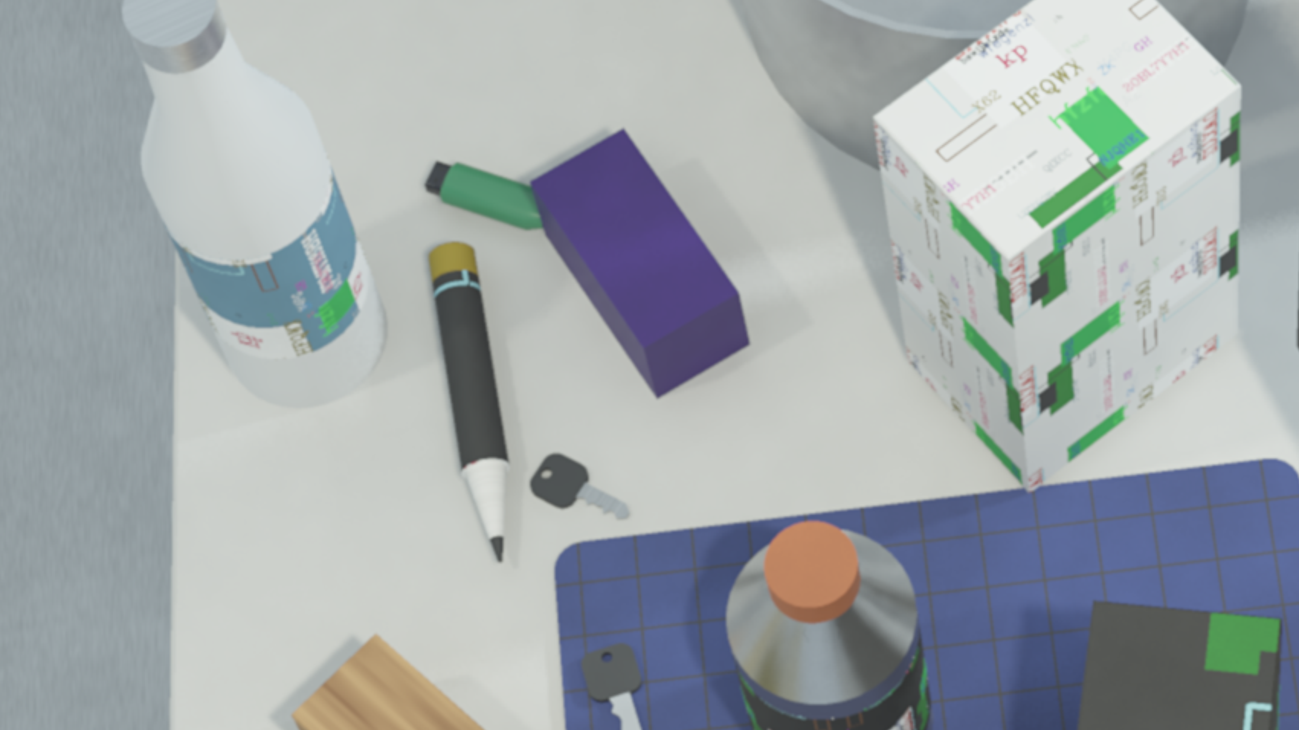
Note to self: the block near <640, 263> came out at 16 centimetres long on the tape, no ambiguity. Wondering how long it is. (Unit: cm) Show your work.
Actual size ≈ 16.0 cm (as stated)
There's nothing to calculate: the length is 16.0 cm.
